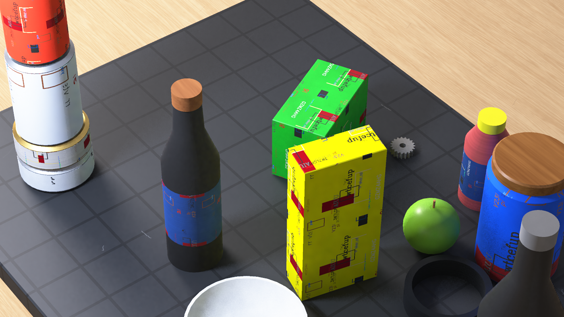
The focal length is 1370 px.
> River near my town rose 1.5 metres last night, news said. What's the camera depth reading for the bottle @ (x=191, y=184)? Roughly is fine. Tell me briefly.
The camera is 1.4 metres from the bottle @ (x=191, y=184).
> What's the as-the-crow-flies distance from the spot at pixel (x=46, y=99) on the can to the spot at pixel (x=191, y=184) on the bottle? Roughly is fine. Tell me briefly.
They're about 0.2 metres apart.
